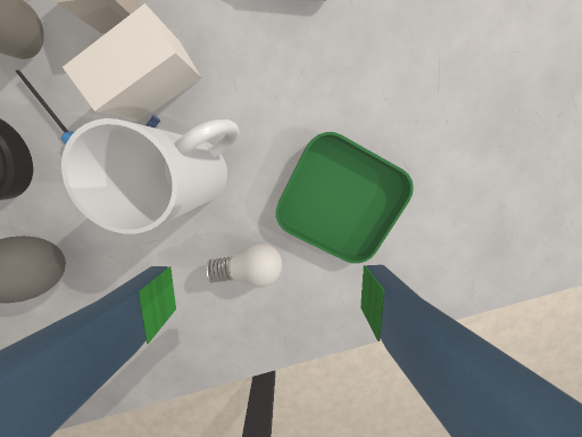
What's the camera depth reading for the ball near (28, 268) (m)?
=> Approximately 0.214 m.
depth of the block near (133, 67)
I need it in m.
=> Approximately 0.17 m.
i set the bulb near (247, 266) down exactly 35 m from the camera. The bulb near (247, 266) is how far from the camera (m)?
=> 35 m can't be right. It looks like about 0.22 m.
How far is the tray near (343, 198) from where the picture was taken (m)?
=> Approximately 0.244 m.
